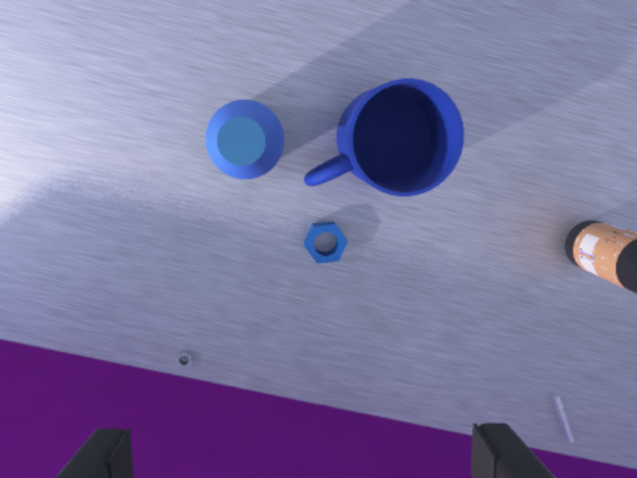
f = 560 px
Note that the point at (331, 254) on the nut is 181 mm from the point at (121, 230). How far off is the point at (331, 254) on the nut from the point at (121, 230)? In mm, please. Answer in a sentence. I get 181 mm.
